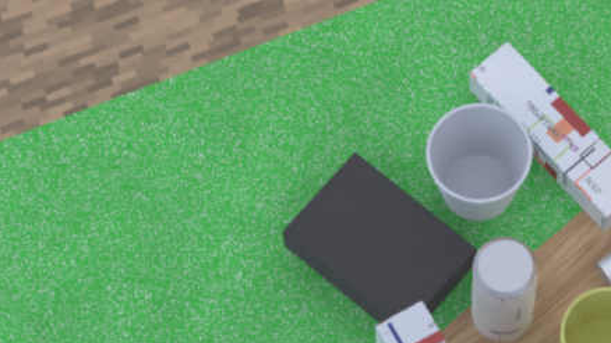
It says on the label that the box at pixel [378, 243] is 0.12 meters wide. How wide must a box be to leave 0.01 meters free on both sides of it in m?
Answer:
0.14 meters
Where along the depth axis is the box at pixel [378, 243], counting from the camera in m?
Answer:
2.73 meters
